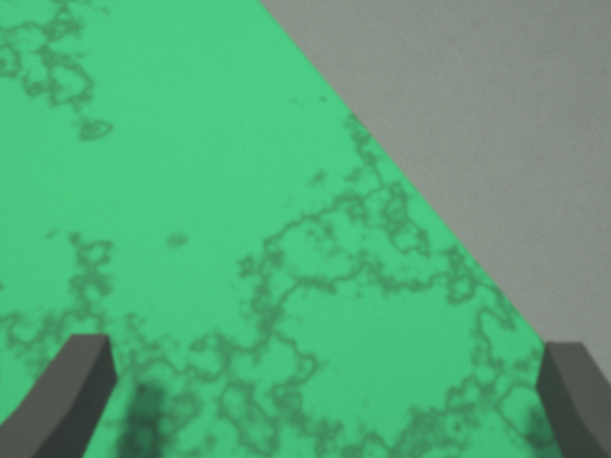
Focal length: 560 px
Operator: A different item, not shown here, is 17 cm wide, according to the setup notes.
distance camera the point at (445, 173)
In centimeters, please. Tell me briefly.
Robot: Relative to the camera, the point at (445, 173) sits at a depth of 109.3 cm.
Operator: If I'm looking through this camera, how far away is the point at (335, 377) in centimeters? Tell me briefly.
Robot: Relative to the camera, the point at (335, 377) sits at a depth of 16.9 cm.
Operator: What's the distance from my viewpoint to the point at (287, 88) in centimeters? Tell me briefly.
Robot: The distance between the lens and the point at (287, 88) is 20 cm.
